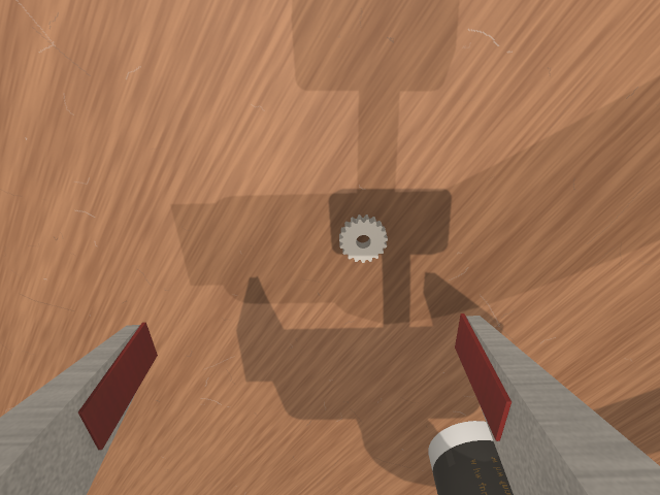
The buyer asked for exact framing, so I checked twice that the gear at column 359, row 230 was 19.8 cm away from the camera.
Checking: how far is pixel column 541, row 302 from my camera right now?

About 22.6 cm.

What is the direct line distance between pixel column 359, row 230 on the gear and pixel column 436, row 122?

About 6.8 cm.

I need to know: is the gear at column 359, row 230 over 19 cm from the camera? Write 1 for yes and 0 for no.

1

